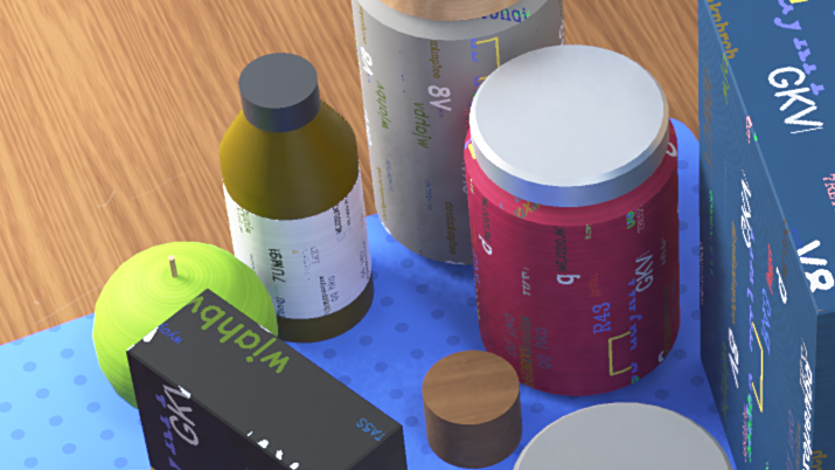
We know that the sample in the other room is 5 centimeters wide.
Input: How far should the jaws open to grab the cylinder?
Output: 4 centimeters
